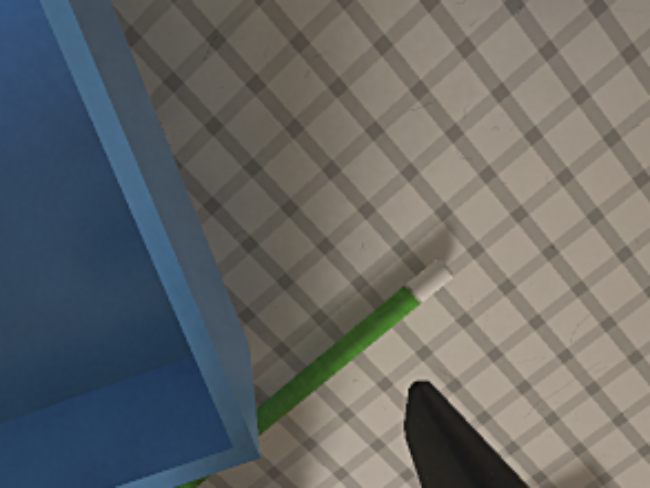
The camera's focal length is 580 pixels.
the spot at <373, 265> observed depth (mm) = 198
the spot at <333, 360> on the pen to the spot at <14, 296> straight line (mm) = 109
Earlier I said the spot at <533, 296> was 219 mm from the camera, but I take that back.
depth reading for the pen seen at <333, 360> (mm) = 196
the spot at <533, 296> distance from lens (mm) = 211
